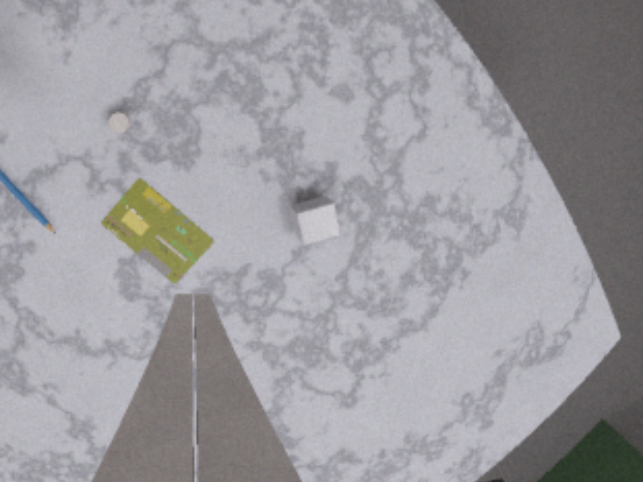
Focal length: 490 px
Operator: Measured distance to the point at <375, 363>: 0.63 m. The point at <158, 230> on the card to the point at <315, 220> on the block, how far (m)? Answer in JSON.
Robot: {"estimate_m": 0.169}
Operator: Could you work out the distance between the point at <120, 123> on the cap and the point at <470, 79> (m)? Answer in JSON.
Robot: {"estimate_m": 0.405}
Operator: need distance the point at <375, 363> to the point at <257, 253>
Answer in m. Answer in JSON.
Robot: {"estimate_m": 0.222}
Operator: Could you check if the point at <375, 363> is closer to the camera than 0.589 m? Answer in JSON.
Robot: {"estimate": false}
